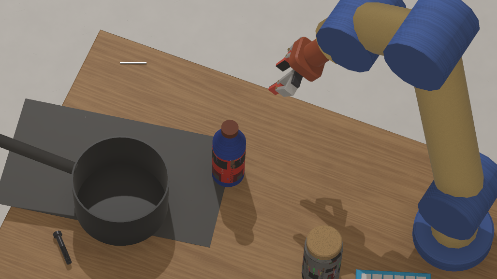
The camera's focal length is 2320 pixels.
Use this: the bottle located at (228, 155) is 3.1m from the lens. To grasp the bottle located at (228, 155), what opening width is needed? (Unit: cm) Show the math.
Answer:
Depth = 310.0 cm (given)
Endpoints: (212, 152), (245, 154)
Size in the image = √((245 − 212)² + (154 − 152)²) = 33 px
Real size = depth × size in the image ÷ focal length = 310.0 × 33 ÷ 2320 = 4.4 cm
